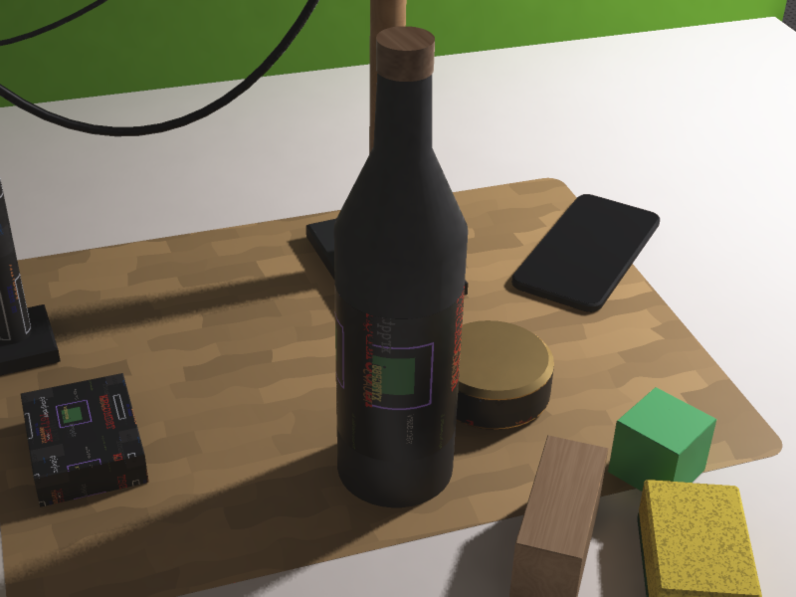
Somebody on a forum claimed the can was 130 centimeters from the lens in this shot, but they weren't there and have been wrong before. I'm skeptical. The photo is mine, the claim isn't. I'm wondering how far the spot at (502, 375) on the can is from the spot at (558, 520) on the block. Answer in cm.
15 centimeters.

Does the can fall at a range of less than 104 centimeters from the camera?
Yes.

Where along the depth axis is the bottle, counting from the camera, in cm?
66 centimeters.

